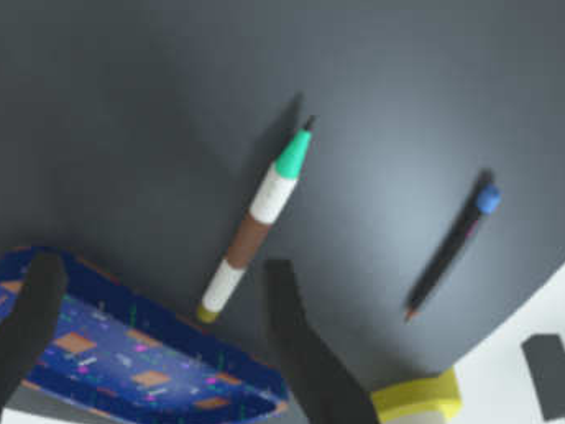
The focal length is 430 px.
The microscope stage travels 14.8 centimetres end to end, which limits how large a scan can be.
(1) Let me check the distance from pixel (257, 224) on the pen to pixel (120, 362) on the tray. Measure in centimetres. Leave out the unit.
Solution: 14.3
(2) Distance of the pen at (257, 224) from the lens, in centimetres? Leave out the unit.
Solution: 14
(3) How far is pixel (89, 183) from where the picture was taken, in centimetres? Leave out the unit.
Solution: 13.2
